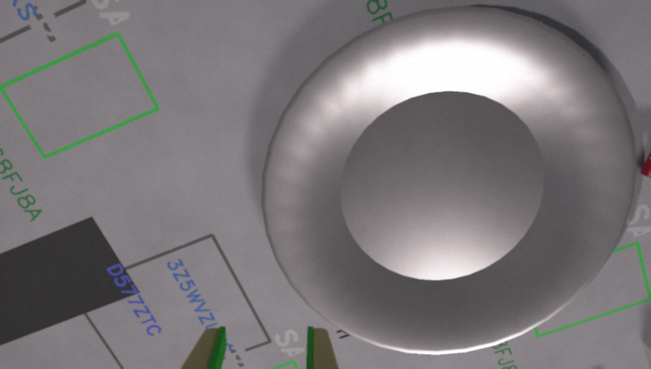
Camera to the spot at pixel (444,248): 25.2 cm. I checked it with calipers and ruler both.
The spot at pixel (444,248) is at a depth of 25.2 cm.
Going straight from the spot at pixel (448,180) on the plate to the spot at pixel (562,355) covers 11.7 cm.
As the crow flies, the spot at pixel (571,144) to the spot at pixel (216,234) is 16 cm.
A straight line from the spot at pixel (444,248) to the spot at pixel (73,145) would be 17.1 cm long.
